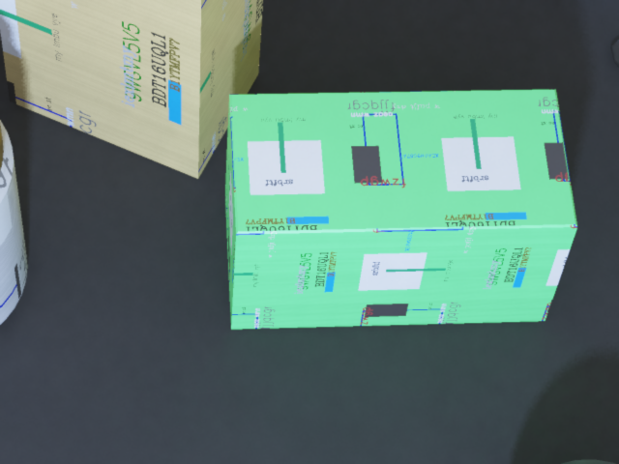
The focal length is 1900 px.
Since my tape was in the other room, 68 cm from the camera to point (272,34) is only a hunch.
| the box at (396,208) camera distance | 73 cm |
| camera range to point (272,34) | 86 cm |
